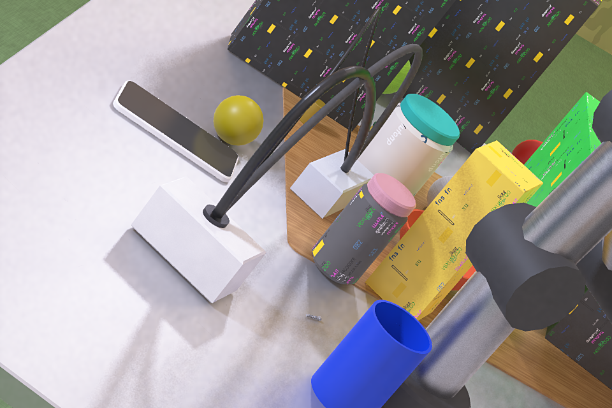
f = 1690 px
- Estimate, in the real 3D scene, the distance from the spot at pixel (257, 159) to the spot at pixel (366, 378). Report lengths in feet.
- Around 0.8 ft.
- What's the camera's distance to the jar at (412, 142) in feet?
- It's 6.5 ft away.
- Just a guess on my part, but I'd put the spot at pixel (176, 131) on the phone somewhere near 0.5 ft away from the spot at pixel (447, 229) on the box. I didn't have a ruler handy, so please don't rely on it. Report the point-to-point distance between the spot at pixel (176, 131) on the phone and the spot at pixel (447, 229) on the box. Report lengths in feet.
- They're about 1 ft apart.
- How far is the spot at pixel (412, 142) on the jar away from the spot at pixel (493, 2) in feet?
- approx 1.4 ft
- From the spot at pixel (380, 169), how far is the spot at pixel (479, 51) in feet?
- Somewhere around 1.4 ft.
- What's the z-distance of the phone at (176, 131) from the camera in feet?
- Maybe 6.1 ft.
